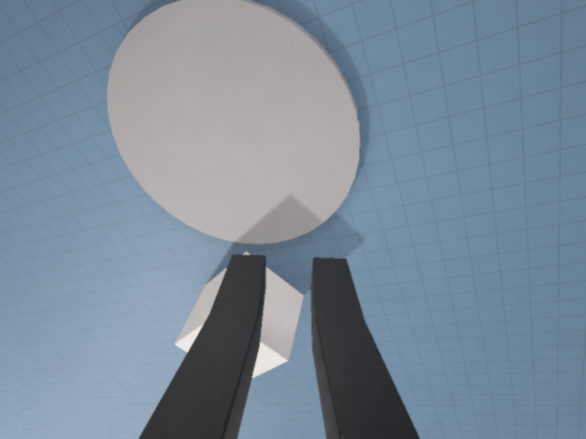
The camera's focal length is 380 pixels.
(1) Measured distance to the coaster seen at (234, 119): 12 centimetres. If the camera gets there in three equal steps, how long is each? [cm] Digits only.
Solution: 4
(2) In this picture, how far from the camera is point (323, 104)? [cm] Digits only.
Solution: 11.1
